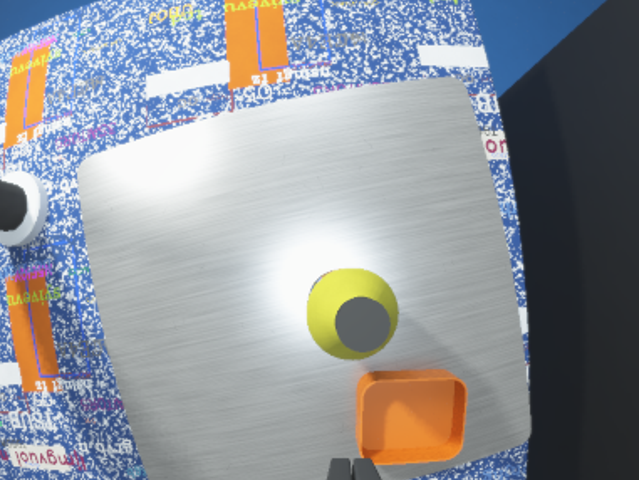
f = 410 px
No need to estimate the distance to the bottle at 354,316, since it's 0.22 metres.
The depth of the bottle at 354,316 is 0.22 metres.
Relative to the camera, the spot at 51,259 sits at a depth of 0.41 metres.
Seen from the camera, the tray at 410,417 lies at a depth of 0.4 metres.
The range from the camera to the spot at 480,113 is 0.44 metres.
